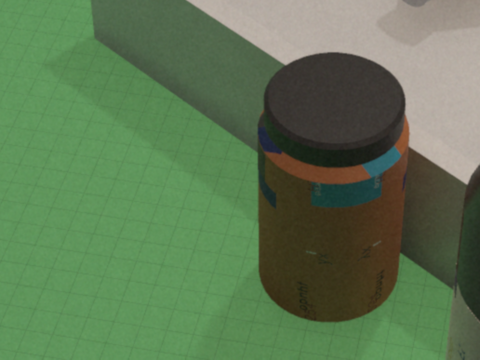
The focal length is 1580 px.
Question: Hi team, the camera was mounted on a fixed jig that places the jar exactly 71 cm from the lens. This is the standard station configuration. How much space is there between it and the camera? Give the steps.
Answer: Depth = 71.0 cm (from the question)
No estimate is needed, so the answer is 71.0 cm.
